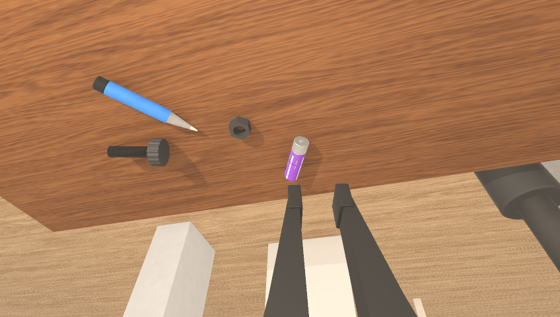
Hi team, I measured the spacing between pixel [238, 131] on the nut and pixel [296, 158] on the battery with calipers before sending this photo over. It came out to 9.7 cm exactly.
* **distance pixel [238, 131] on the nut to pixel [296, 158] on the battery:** 9.7 cm
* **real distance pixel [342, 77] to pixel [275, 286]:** 30.1 cm
